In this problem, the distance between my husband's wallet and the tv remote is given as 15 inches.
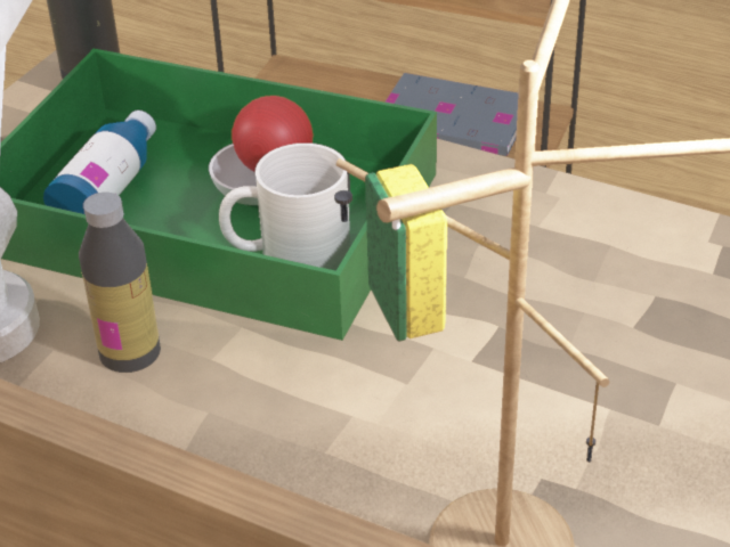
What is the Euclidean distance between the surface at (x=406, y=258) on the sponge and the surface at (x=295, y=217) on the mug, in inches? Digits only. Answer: 17
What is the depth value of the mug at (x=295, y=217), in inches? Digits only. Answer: 48
